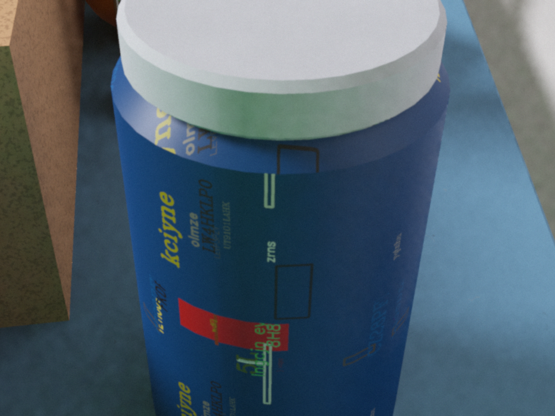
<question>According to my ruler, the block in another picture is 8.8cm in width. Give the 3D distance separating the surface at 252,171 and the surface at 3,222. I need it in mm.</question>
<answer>139</answer>
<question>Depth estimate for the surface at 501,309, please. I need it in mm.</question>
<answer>323</answer>
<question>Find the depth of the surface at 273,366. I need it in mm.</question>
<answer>215</answer>
